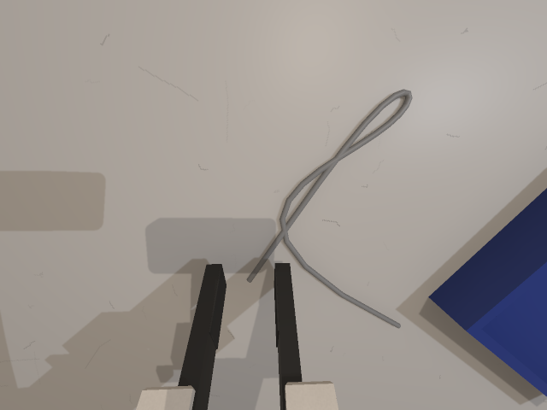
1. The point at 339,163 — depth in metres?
0.128
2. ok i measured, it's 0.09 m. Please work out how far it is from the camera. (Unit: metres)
0.09
